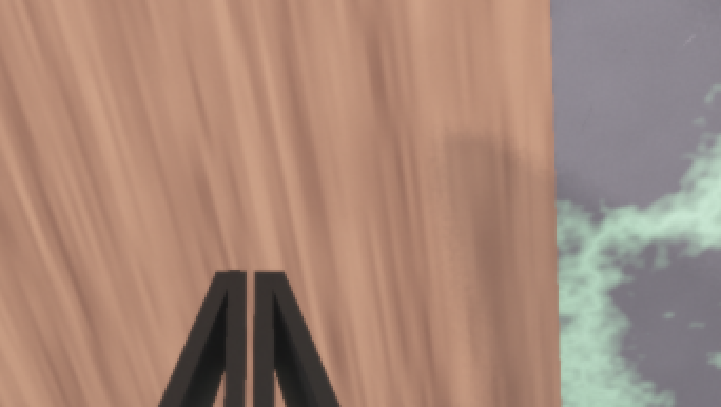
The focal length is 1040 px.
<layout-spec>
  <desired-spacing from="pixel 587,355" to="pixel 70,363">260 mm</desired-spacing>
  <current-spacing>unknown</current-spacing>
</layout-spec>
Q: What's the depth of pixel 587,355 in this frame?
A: Approx. 311 mm
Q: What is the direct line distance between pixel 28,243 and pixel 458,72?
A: Approx. 122 mm
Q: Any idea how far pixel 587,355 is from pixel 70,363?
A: Approx. 149 mm
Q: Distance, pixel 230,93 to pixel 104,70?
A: Approx. 31 mm
